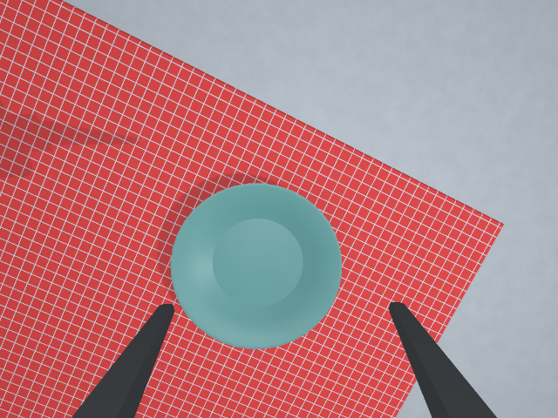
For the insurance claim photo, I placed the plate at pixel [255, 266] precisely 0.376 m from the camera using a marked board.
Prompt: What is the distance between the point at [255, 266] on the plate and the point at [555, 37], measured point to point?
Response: 2.029 m.

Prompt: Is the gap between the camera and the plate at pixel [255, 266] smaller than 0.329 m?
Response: No.

